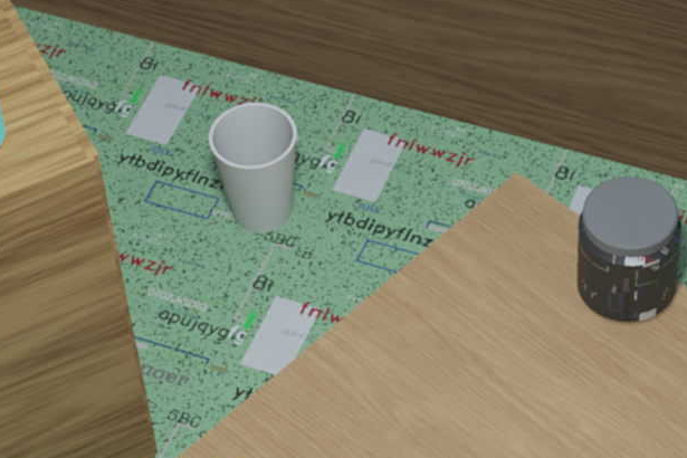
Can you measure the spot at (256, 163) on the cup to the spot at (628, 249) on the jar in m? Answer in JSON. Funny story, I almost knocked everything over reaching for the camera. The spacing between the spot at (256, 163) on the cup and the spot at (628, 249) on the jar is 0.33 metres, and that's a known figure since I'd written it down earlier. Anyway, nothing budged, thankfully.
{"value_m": 0.33}
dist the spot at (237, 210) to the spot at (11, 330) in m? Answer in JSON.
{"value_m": 0.34}
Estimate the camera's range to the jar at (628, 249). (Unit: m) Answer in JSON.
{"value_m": 1.86}
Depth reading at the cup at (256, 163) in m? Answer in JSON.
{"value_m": 2.02}
